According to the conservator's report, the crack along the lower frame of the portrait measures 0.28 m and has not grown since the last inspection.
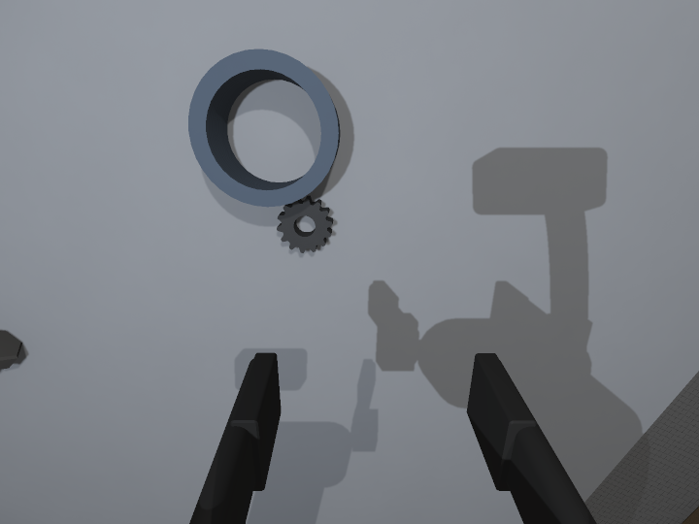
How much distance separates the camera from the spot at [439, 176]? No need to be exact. ~0.32 m
